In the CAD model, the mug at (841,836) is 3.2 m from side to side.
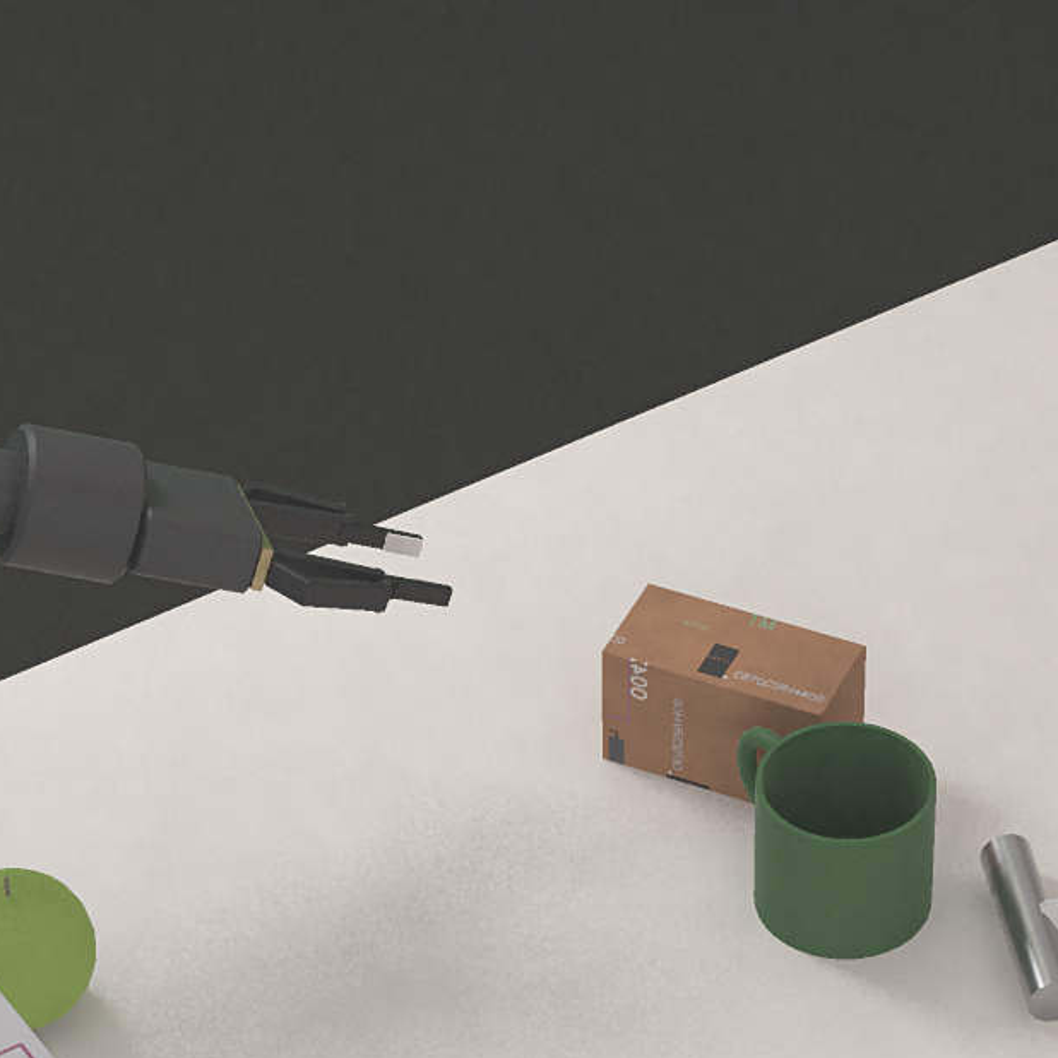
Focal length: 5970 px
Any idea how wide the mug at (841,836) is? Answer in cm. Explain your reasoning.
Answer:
3.2 m can't be right, so I'll go by the picture.
Depth ~ 299.8 cm
Edges: (755, 847), (934, 832)
Span in pixels = sqrt((934 - 755)**2 + (847 - 832)**2) = 180 px
True span = depth * span in pixels / focal length = 299.8 * 180 / 5970 = 9.0 cm
